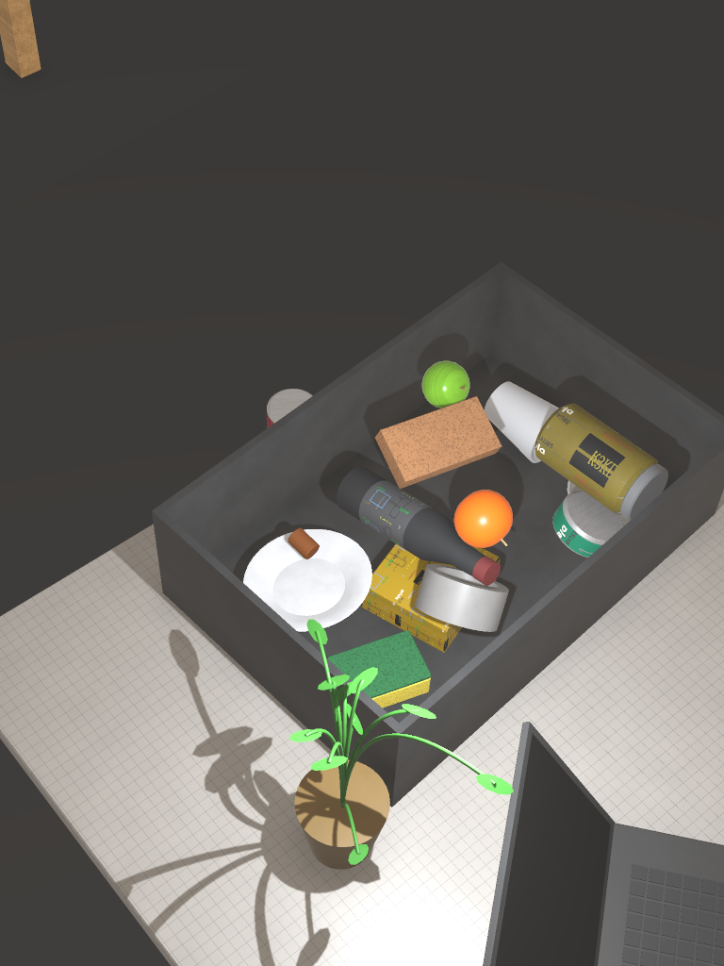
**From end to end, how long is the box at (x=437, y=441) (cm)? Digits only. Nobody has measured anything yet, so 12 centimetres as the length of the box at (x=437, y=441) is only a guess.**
14

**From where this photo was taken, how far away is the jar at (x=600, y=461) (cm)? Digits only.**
183

